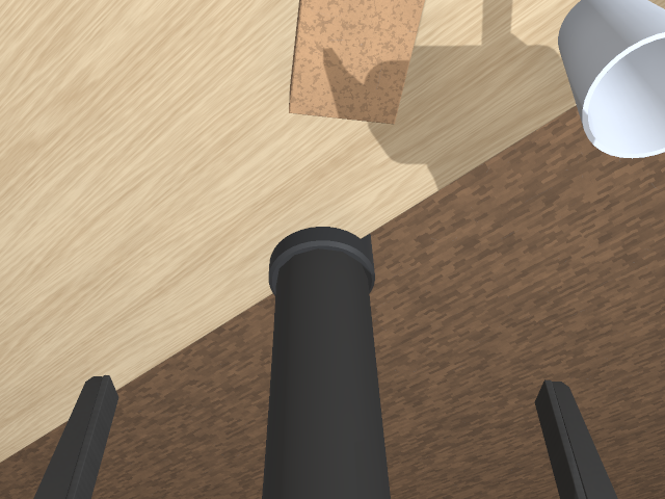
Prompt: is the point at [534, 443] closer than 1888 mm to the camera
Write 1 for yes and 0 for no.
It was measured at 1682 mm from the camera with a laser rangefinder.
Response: 1

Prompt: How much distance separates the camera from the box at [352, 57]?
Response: 283 mm

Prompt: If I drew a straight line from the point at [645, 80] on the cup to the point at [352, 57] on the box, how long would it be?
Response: 138 mm

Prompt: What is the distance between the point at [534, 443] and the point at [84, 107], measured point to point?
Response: 1623 mm

